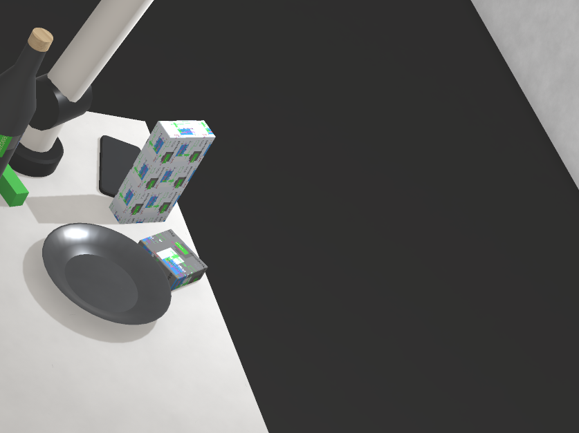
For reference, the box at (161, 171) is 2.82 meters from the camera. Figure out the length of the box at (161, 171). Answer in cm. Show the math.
Depth = 282.0 cm (your figure)
Edge pixels: (129, 223), (191, 120)
Size in pixels = sqrt((191 - 129)^2 + (223 - 120)^2) = 120 px
Focal length ≈ 1910 px
Physical size = depth * size in pixels / focal length = 282.0 * 120 / 1910 = 17.7 cm
